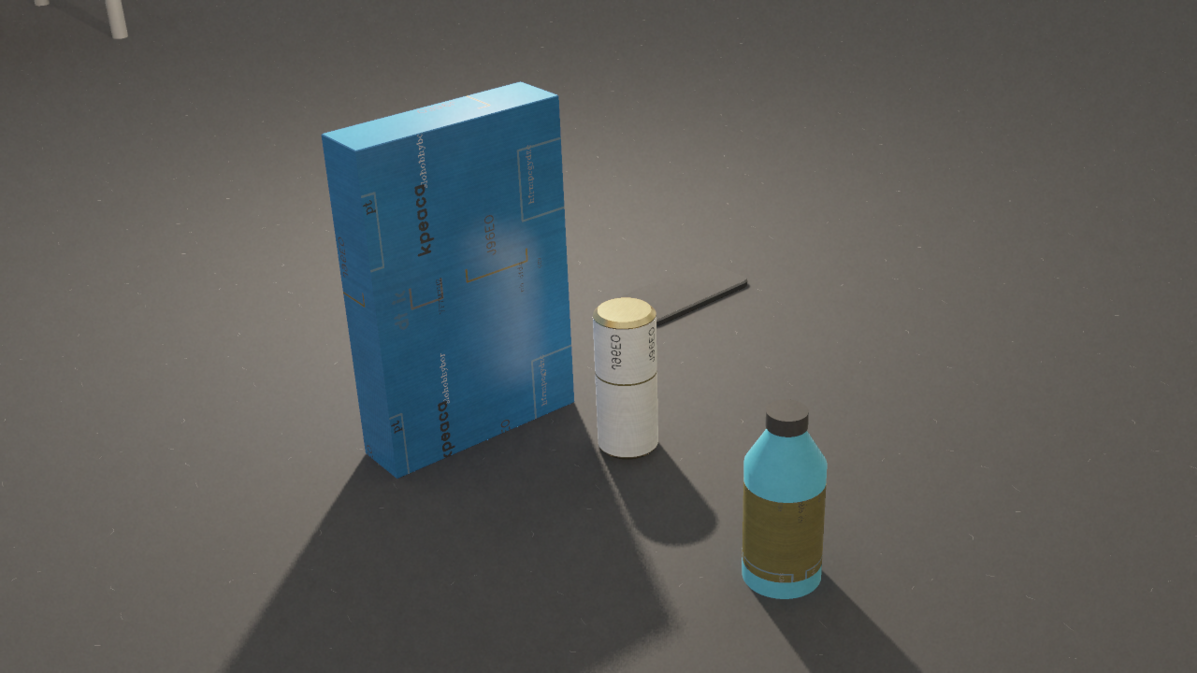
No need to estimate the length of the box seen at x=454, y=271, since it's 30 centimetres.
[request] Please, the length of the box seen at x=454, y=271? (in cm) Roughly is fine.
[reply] 30 centimetres.
